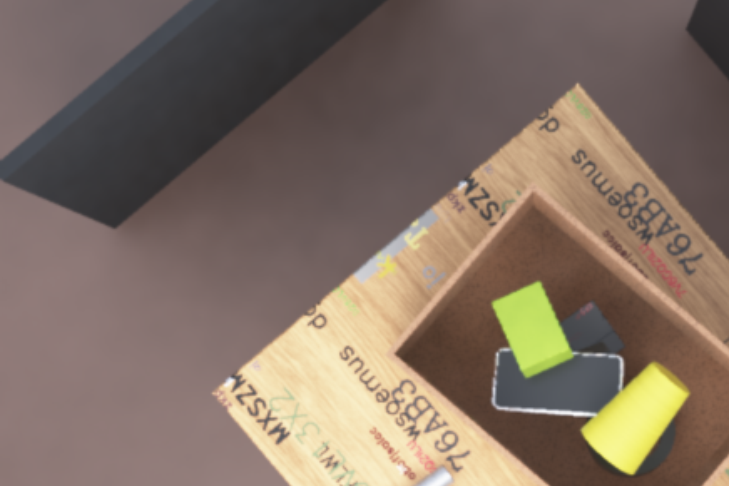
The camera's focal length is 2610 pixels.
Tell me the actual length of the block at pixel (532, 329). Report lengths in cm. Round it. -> 9
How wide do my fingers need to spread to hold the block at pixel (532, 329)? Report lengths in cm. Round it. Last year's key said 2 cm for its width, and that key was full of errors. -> 6
